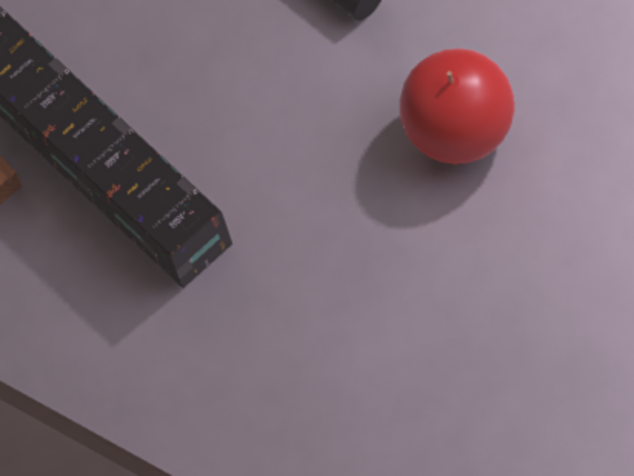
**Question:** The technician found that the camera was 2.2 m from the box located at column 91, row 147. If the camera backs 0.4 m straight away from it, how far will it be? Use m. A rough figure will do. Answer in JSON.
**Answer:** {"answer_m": 2.6}

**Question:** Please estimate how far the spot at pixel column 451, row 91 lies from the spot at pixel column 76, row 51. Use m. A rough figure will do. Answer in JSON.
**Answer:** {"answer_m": 0.2}

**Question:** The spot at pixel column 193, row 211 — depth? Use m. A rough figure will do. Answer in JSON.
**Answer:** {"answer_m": 2.2}

